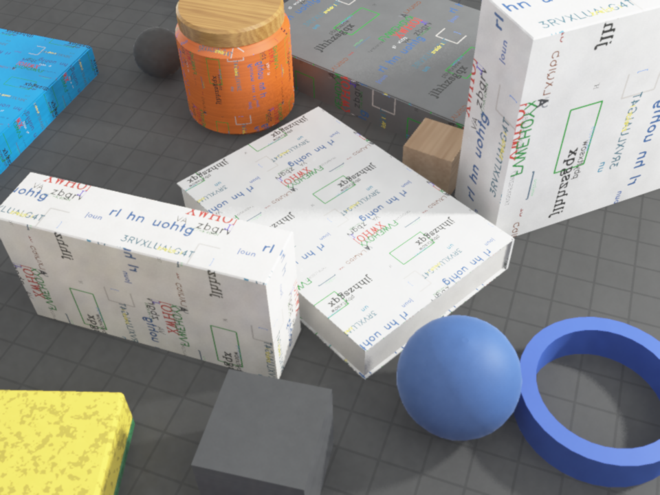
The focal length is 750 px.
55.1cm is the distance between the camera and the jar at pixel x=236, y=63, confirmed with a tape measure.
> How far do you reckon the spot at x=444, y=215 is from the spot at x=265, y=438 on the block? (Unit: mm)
207 millimetres.
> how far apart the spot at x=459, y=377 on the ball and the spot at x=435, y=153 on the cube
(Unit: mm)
203 millimetres.
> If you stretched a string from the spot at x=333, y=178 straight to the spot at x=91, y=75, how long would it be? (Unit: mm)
272 millimetres.
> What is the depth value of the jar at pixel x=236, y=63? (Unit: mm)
551 millimetres.
